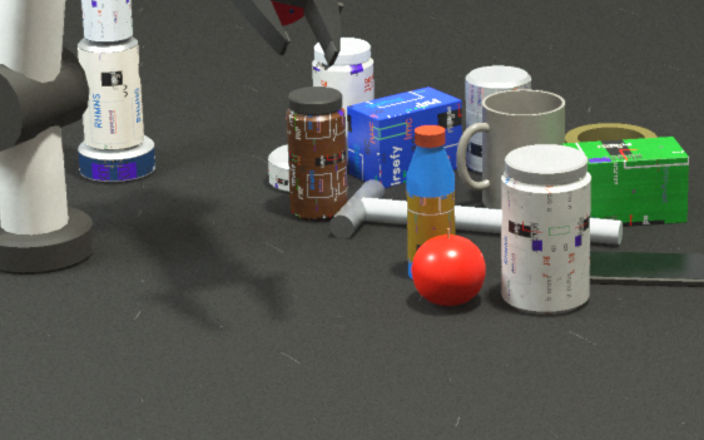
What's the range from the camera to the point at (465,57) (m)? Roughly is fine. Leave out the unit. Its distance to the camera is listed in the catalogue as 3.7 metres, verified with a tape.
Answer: 3.7
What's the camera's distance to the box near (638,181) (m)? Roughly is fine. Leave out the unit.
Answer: 2.9
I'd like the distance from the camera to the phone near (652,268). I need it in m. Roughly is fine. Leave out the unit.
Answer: 2.8
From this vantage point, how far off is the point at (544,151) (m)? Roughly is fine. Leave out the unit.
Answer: 2.7
